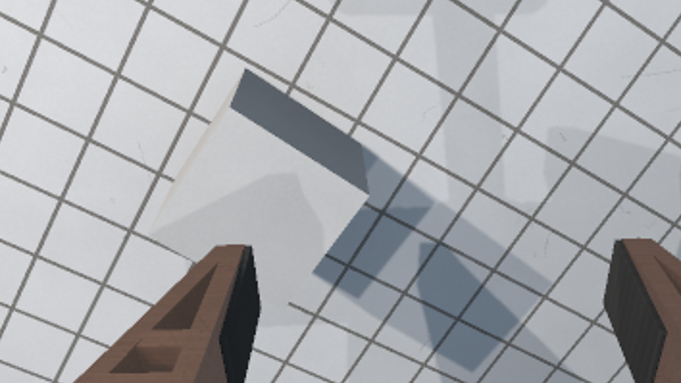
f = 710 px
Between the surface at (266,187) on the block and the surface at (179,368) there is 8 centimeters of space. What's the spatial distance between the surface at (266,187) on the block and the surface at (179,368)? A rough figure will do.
8 centimeters
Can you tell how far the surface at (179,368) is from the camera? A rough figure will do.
about 9 centimeters
